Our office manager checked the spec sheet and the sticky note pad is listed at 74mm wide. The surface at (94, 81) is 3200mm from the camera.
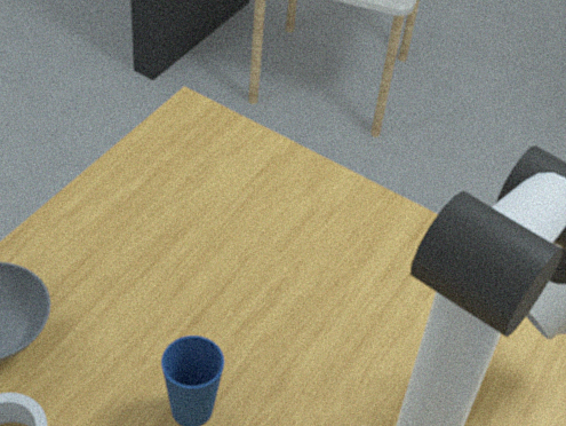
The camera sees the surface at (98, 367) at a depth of 1425mm.
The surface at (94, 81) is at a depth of 3200mm.
